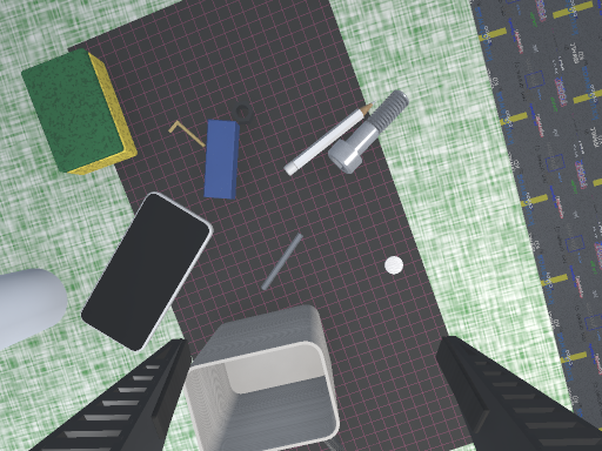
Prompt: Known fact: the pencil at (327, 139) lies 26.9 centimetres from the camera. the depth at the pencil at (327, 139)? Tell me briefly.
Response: The z-distance from the camera to the pencil at (327, 139) is 26.9 centimetres.

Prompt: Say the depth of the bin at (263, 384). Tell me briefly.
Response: The camera is separated from the bin at (263, 384) by 29.1 centimetres.

